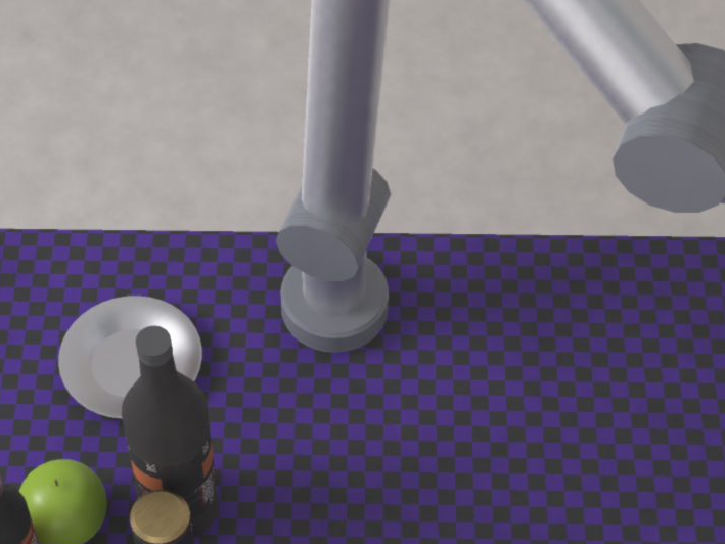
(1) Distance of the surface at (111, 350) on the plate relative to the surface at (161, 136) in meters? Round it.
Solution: 1.3
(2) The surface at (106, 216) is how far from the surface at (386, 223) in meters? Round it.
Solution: 0.5
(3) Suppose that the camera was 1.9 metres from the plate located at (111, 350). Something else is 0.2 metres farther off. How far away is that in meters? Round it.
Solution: 2.1
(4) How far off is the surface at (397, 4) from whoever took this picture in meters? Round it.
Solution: 3.3
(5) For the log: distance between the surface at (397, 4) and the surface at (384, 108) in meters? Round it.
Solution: 0.2
